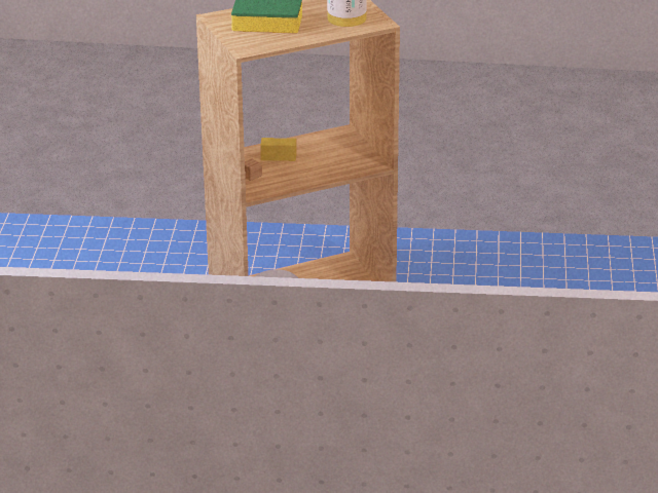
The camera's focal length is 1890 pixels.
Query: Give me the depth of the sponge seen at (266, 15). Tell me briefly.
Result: 9.5 ft or so.
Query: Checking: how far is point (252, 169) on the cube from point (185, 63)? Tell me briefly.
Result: Close to 8.4 ft.
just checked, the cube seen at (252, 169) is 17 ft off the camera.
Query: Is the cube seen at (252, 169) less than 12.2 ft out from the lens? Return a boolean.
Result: false
